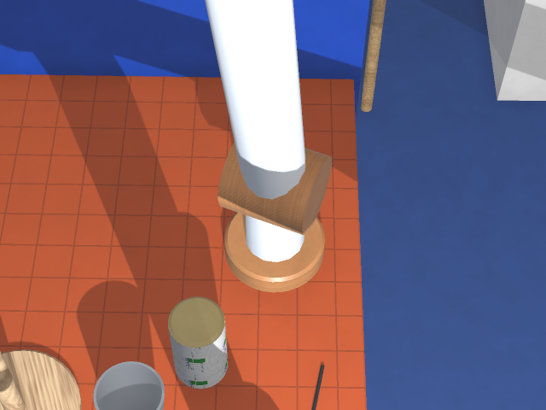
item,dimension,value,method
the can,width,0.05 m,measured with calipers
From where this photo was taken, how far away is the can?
0.95 m

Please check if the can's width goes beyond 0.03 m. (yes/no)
yes

